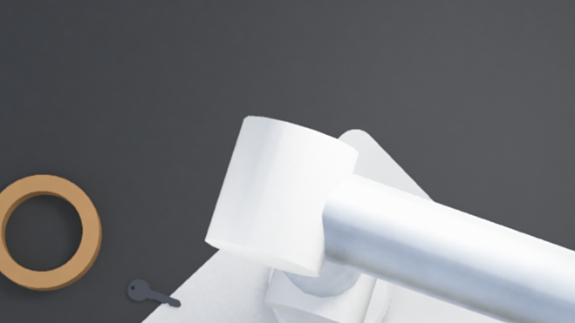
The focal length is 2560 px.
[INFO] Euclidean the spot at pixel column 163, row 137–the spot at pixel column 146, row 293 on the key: 0.15m
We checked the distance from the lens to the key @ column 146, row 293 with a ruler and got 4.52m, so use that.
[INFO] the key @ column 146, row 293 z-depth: 4.52m
